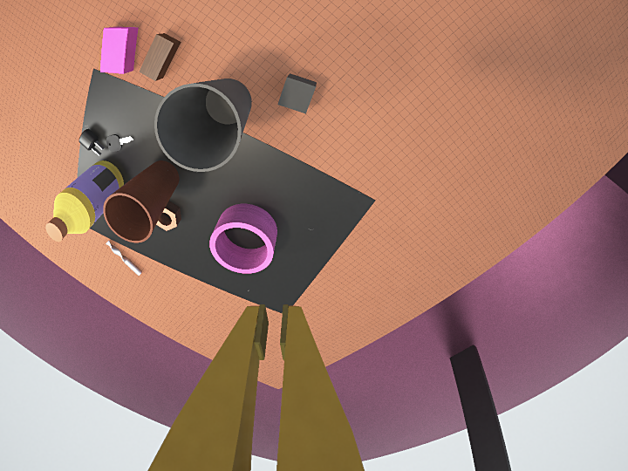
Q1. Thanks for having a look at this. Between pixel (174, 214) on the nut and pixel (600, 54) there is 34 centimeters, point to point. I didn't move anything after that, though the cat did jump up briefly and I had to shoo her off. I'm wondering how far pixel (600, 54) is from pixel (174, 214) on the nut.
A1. 34 centimeters

